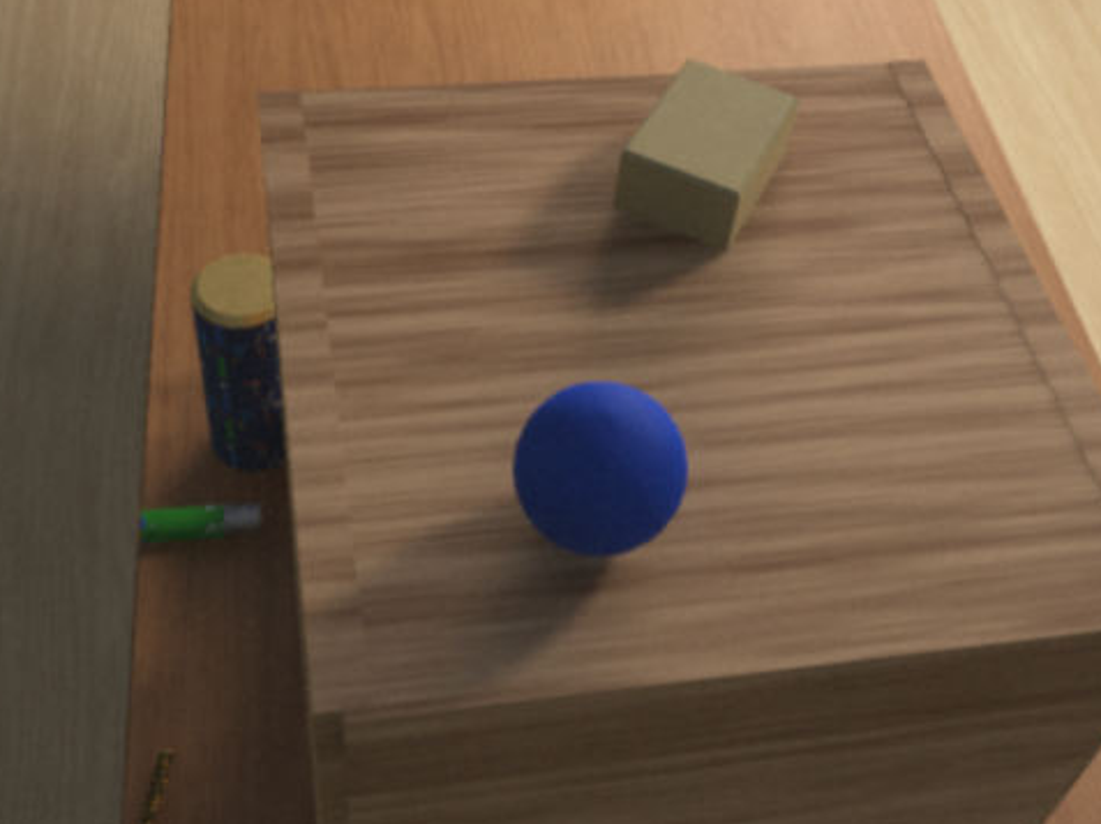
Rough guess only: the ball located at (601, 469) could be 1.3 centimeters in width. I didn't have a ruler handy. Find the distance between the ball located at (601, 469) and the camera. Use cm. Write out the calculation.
True size ≈ 4.7 cm
Edge pixels: (513, 468), (686, 468)
Size in pixels = 686 - 513 = 173 px
Focal length ≈ 1540 px
Distance from the camera = focal length × true size / size in pixels = 1540 × 4.7 / 173 = 41.8 cm
